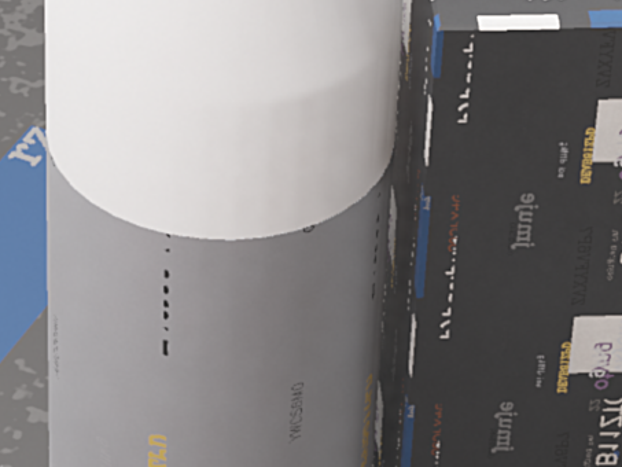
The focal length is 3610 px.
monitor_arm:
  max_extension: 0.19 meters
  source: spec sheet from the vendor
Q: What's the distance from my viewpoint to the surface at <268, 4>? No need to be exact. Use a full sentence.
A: The range from the camera to the surface at <268, 4> is 0.73 meters.
